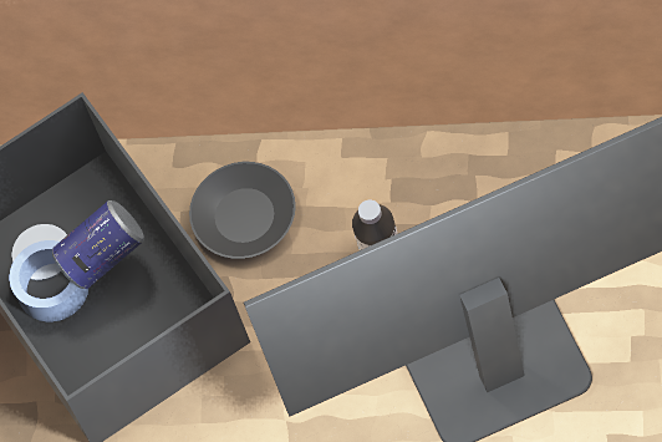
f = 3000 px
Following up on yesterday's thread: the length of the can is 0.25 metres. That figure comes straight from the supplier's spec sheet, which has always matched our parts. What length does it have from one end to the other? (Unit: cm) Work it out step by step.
Real size = 25.0 cm (as stated)
So the length is 25.0 cm.
